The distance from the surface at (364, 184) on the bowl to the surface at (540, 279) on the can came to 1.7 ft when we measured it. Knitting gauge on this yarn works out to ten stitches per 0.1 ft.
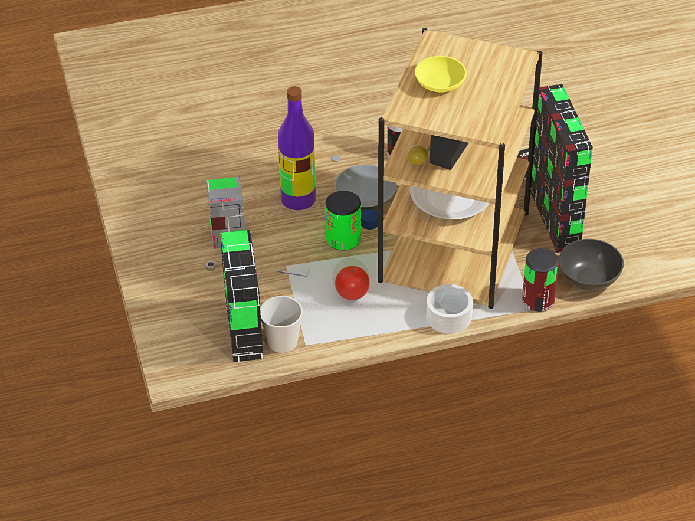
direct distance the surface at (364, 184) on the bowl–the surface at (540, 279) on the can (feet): 1.7
